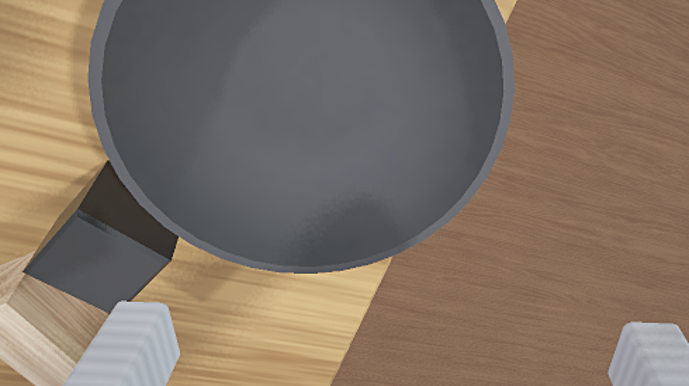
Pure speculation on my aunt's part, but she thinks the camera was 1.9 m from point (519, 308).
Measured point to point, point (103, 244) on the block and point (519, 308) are 1.162 m apart.
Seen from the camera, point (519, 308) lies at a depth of 1.19 m.
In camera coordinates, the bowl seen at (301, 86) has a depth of 0.164 m.
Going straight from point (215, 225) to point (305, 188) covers 0.032 m.
